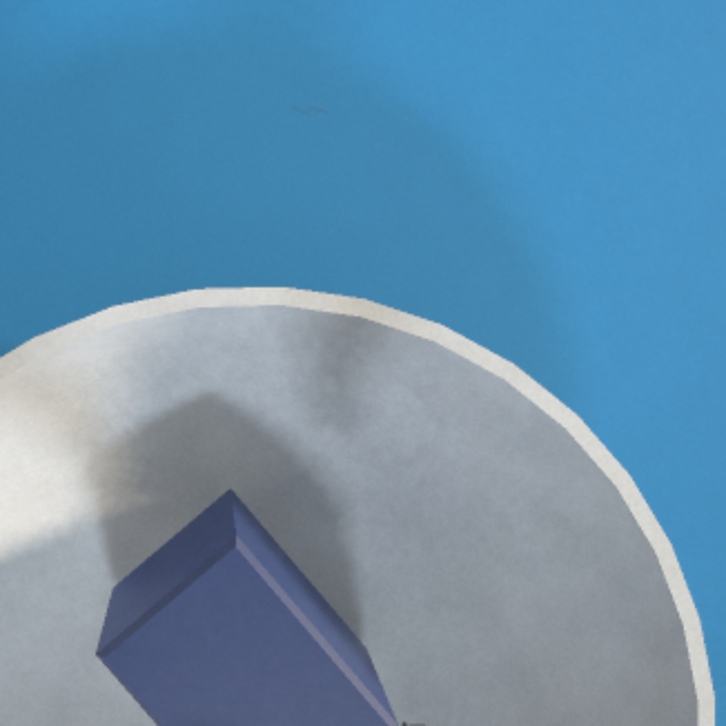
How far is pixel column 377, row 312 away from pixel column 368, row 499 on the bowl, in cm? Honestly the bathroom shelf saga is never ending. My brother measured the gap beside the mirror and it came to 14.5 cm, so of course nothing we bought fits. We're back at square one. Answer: 6.3 cm
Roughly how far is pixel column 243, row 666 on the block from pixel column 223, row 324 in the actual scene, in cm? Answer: 6 cm
